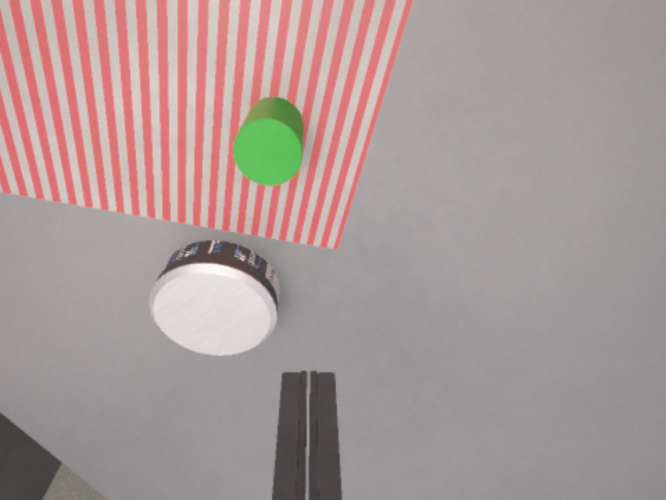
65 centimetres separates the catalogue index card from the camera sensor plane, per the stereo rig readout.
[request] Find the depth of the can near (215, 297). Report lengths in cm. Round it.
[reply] about 23 centimetres
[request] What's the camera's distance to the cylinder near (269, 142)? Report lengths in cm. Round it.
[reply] about 17 centimetres
